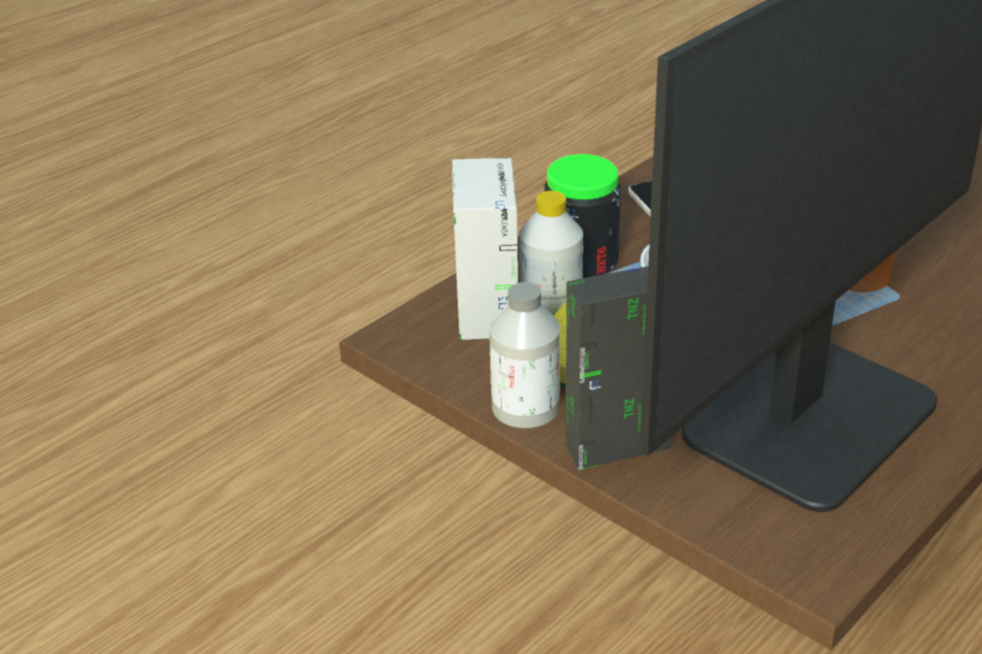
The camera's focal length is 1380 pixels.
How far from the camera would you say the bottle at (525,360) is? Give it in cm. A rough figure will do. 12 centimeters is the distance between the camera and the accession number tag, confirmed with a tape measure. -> 126
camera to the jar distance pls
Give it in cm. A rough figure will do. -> 145
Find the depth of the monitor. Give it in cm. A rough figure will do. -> 112
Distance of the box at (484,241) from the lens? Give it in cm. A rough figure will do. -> 135
